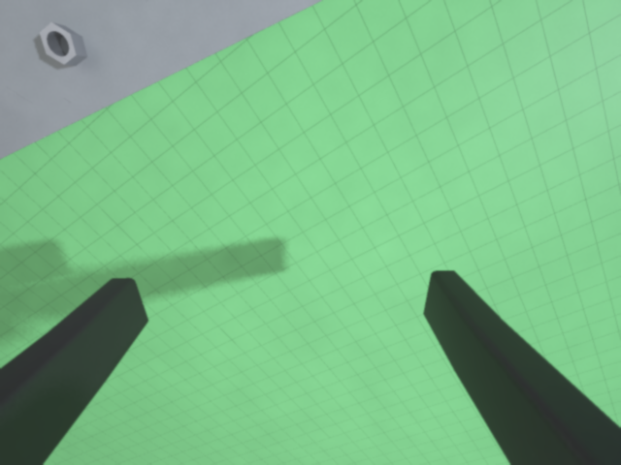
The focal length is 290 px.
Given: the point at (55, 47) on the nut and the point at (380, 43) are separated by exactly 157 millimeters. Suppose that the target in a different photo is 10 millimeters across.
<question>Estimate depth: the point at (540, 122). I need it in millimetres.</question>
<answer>About 148 millimeters.</answer>
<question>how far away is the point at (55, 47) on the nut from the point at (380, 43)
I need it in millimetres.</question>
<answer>157 millimeters.</answer>
